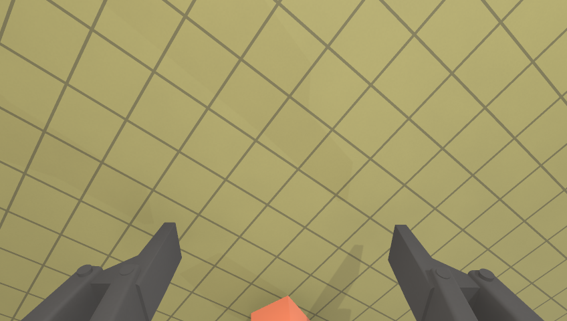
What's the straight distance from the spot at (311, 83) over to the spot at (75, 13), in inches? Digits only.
3.6
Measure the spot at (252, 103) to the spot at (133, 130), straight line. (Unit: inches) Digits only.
2.1
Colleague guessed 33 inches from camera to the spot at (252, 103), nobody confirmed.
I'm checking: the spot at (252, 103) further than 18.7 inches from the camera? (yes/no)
no
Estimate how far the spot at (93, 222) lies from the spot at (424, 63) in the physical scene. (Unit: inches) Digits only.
6.7
